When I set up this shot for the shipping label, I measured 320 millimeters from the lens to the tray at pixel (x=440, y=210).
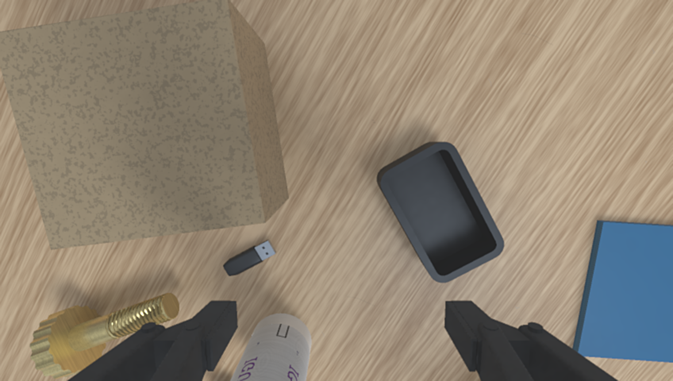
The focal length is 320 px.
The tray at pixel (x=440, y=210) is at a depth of 320 millimeters.
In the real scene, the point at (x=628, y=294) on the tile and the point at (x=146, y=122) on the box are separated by 461 millimeters, point to point.
